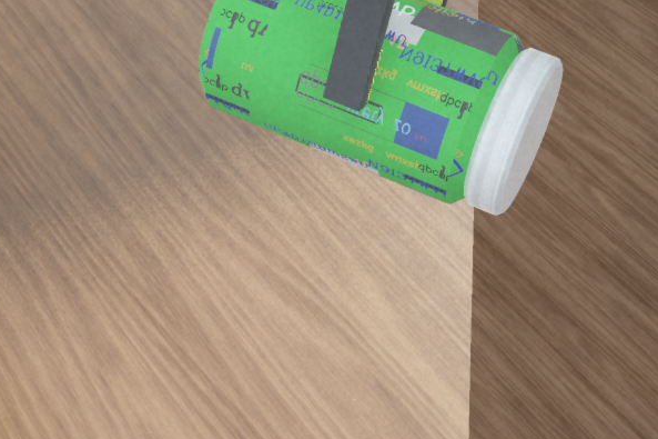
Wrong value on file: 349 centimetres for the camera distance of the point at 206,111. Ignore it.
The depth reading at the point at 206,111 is 209 centimetres.
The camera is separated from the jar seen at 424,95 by 55 centimetres.
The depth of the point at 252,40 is 56 centimetres.
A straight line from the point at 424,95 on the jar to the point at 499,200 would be 5 centimetres long.
